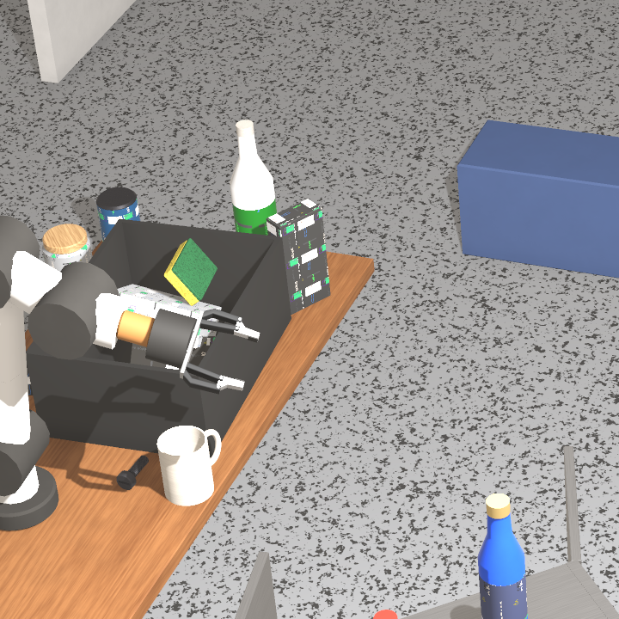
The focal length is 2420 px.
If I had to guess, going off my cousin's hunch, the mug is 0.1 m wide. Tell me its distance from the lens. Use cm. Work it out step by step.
Actual size ≈ 7.8 cm
Endpoints: (161, 465), (211, 465)
Size in the image = 211 - 161 = 50 px
Depth = focal length · actual size / size in the image = 2420 · 7.8 / 50 = 377.5 cm
